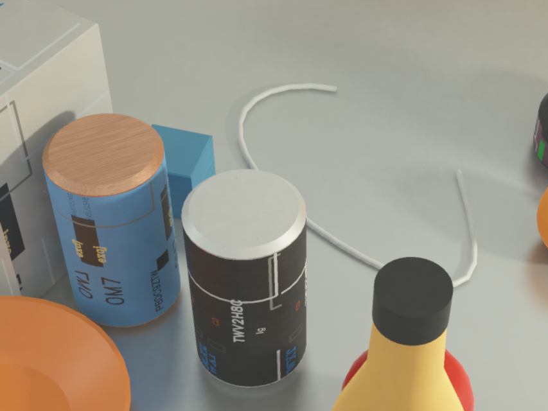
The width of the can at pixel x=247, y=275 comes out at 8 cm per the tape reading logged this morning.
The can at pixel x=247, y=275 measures 8 cm across.
